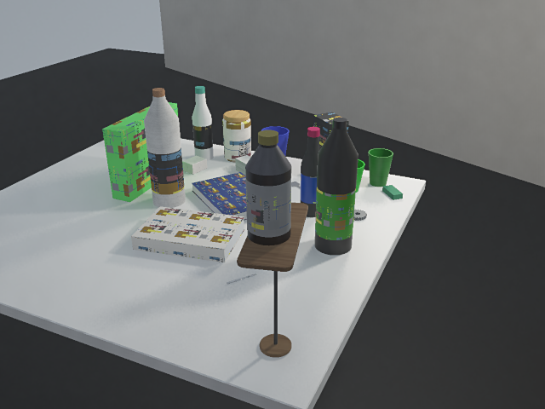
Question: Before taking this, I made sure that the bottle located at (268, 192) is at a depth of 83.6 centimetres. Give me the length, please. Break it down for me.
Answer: Depth: about 83.6 cm, as given
Endpoints: (268, 130), (268, 244)
Size in the image = 244 - 130 = 114 px
Focal length: about 560 px
True size = depth * size in the image / focal length = 83.6 * 114 / 560 = 17.0 cm
